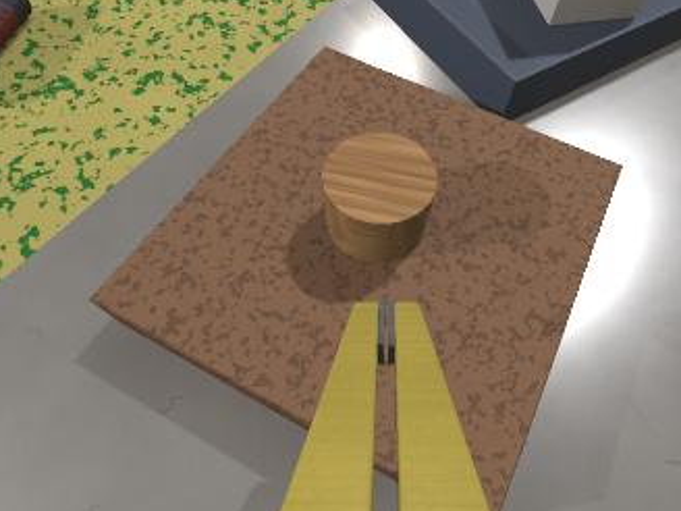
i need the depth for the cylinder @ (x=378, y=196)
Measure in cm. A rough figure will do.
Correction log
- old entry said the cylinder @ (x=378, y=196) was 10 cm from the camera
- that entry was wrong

13 cm.

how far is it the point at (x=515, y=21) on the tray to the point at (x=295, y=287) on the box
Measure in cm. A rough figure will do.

21 cm.

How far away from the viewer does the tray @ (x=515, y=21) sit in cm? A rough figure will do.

24 cm.

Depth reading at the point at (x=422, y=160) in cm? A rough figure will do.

14 cm.

